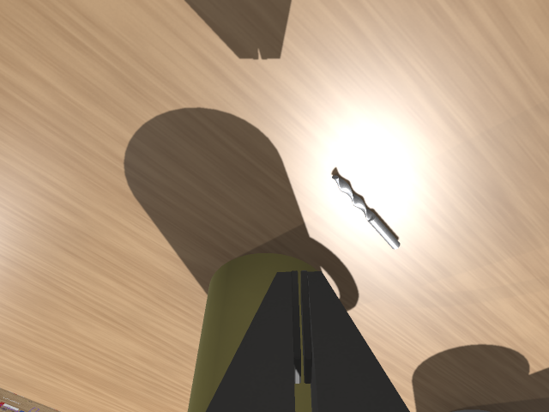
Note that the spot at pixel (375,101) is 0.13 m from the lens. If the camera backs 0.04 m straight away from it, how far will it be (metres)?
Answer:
0.17 m
